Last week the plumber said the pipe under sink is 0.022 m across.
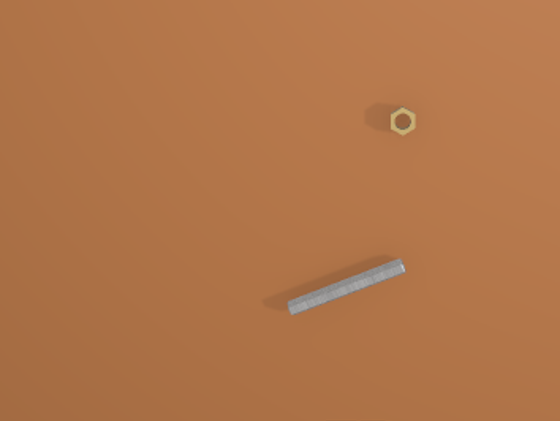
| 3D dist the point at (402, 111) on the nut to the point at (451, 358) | 0.11 m |
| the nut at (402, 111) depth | 0.25 m |
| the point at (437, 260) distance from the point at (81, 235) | 0.15 m |
